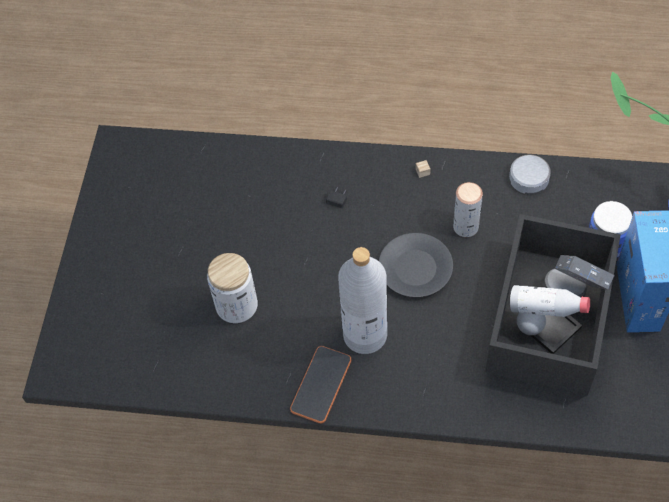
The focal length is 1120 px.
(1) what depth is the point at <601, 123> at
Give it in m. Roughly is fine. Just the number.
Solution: 3.3
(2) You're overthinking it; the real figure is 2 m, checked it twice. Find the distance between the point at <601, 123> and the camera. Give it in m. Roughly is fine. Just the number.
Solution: 2
